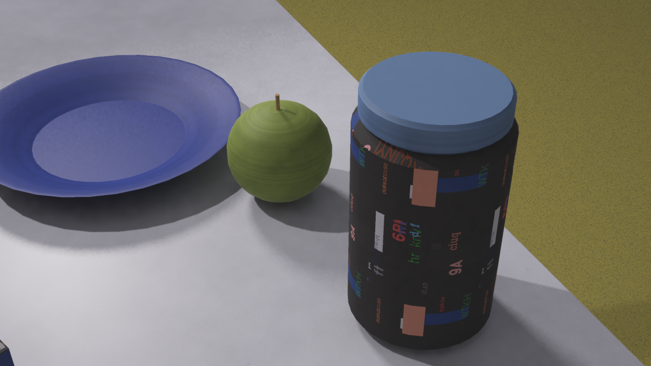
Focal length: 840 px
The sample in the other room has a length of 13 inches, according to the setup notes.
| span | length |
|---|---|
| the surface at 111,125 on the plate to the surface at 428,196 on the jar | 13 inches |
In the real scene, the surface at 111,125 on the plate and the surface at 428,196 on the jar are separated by 13 inches, point to point.
